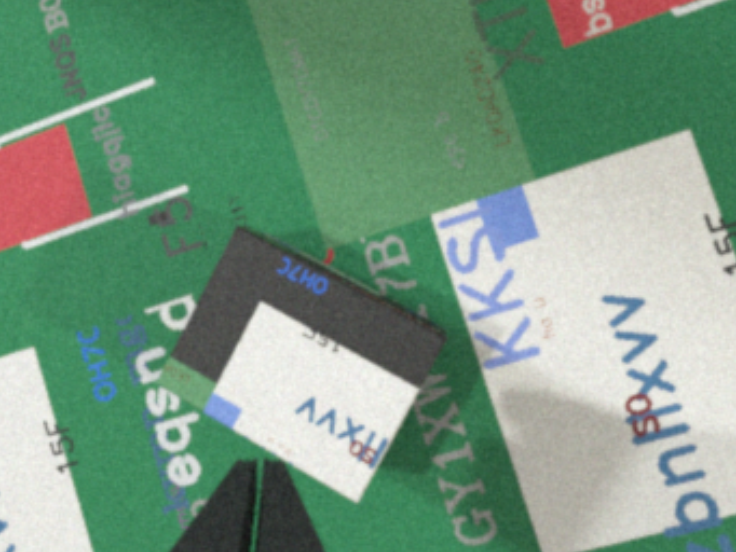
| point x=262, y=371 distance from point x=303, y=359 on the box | 0.014 meters. |
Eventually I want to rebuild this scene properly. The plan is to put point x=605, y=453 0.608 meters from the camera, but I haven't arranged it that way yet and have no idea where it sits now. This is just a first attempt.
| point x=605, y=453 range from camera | 0.264 meters. |
